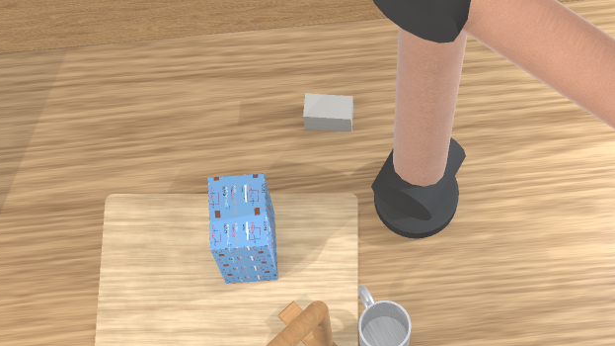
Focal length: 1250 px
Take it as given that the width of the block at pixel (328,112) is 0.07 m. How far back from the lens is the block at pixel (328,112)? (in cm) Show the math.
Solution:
True size: about 7.0 cm (from the question)
Edges: (304, 111), (352, 114)
Apparent size = sqrt((352 - 304)^2 + (114 - 111)^2) = 48 px
Depth = focal length * true size / apparent size = 1250 * 7.0 / 48 = 182.3 cm
